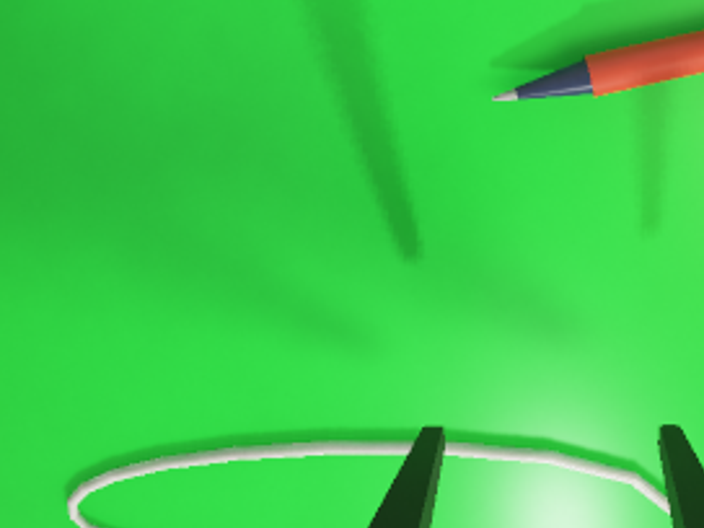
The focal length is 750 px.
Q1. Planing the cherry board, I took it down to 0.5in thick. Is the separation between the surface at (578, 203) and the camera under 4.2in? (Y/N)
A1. N

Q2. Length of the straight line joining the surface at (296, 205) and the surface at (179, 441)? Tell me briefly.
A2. Looks like 3.3in.

